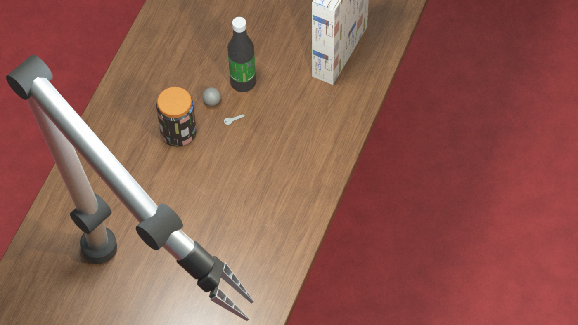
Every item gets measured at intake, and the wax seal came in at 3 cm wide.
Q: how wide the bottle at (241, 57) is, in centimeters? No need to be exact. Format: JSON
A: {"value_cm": 6}
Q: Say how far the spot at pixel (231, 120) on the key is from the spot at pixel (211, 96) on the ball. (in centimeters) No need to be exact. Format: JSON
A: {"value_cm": 7}
